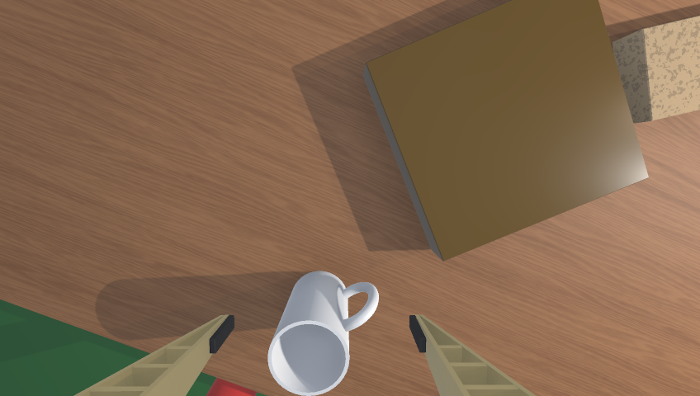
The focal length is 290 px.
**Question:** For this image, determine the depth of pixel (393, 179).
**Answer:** 32 cm

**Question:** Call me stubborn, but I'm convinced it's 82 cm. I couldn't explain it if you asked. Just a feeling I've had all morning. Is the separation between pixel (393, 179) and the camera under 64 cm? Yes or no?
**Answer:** yes

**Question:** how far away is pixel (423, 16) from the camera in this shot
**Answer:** 30 cm

